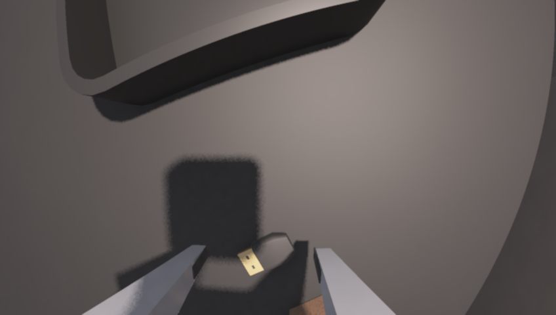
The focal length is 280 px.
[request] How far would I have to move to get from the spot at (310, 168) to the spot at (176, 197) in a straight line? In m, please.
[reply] Roughly 0.074 m.
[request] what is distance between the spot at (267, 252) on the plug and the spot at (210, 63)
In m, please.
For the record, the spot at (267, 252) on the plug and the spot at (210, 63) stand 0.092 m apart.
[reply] 0.092 m.
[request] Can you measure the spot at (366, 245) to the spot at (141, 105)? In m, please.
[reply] Roughly 0.142 m.
